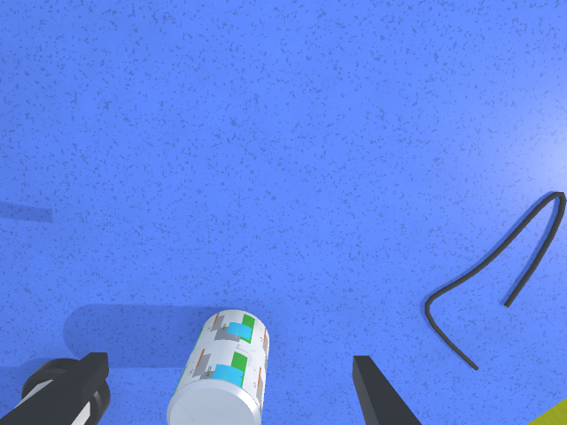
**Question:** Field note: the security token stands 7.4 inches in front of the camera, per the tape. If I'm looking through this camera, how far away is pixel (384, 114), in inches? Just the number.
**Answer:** 12.1

